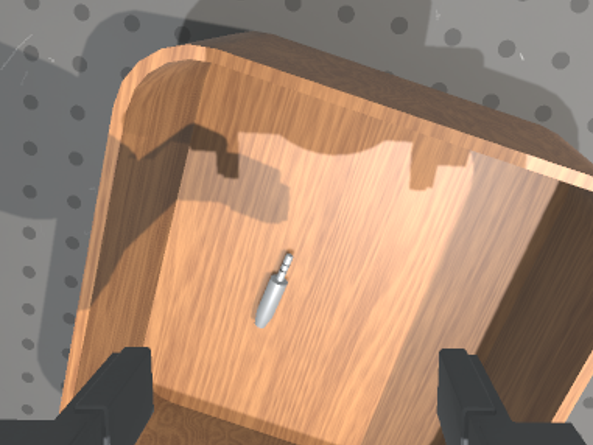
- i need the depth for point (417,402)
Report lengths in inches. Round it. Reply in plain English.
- Approximately 11 inches.
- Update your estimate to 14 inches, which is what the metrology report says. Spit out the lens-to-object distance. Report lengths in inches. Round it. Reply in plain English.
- 14 inches, as you mentioned.
